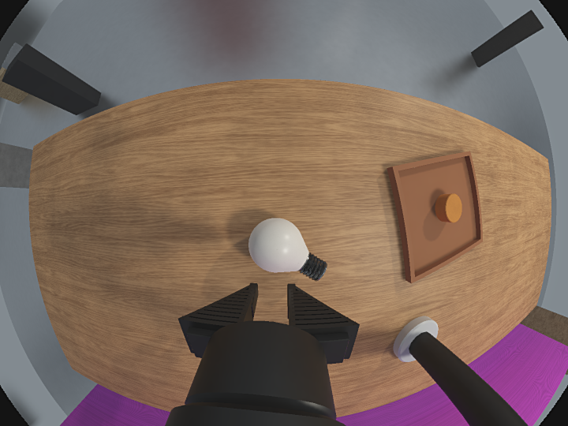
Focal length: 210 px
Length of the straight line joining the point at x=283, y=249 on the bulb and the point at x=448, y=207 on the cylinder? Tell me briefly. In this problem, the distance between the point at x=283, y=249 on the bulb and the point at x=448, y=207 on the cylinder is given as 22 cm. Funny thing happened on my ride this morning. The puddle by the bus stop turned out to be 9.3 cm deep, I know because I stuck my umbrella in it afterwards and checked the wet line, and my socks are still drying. 22 cm, as you mentioned.
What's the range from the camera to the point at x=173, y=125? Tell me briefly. The camera is 21.3 cm from the point at x=173, y=125.
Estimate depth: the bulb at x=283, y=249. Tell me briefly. 17.2 cm from the camera.
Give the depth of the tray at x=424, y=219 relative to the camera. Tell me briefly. The depth is 23 cm.
